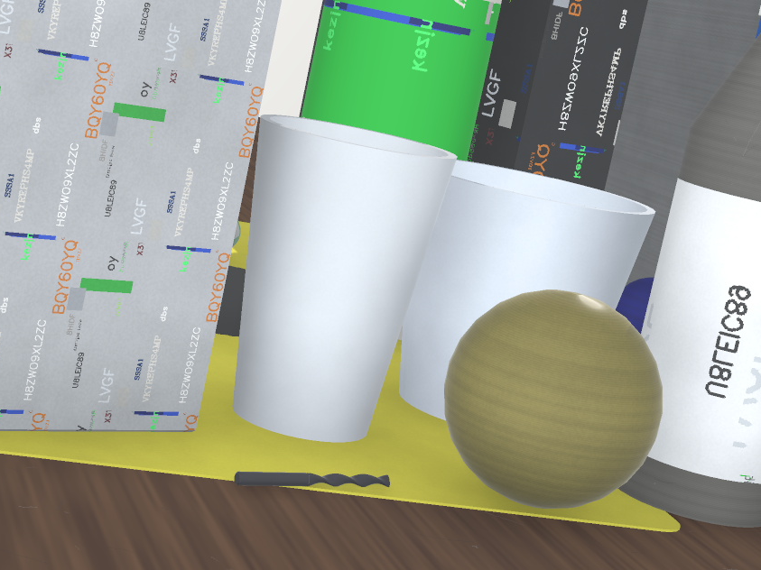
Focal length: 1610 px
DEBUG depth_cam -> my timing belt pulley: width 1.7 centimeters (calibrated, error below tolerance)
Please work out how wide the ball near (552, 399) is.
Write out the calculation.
Depth ≈ 48.0 cm
Edge pixels: (444, 399), (662, 399)
Apparent size = 662 - 444 = 218 px
Physical size = depth * apparent size / focal length = 48.0 * 218 / 1610 = 6.5 cm
